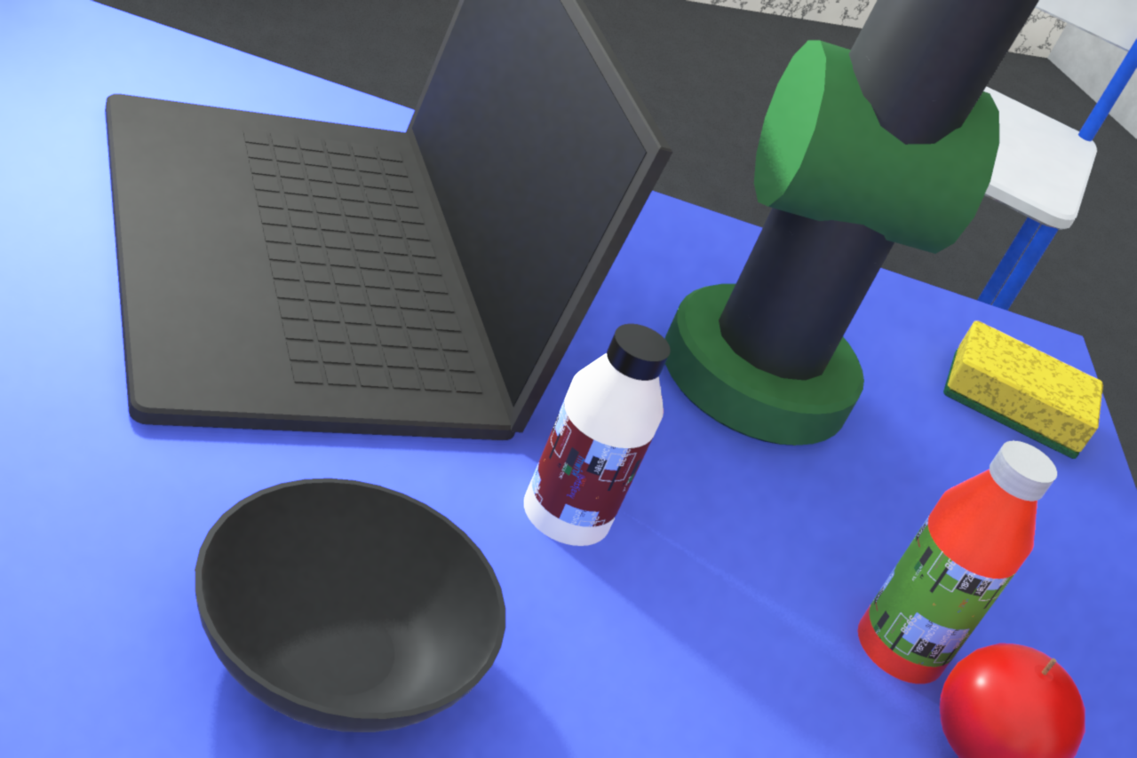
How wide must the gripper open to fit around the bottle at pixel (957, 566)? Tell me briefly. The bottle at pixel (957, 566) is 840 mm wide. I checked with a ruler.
About 51 mm, going by the photo. Is 840 mm a typo?
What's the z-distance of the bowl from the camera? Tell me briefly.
It's 687 mm away.
